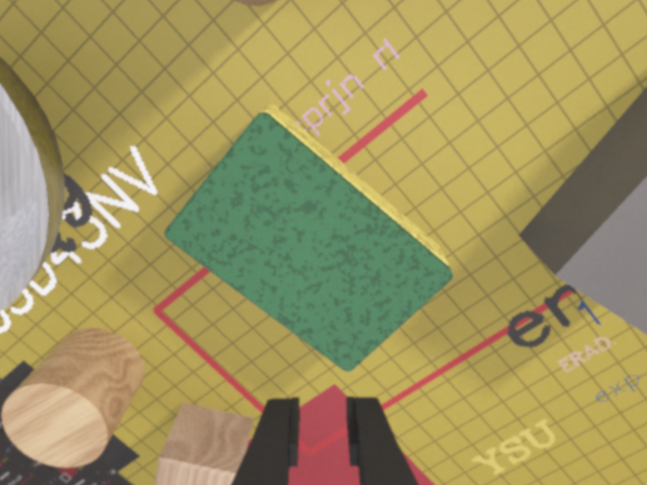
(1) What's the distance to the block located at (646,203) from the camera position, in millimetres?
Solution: 142
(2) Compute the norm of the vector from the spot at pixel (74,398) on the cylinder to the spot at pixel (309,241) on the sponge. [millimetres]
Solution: 104
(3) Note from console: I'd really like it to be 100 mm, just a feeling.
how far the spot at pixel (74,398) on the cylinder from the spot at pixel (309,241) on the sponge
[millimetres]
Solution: 104
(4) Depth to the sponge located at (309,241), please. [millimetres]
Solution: 161
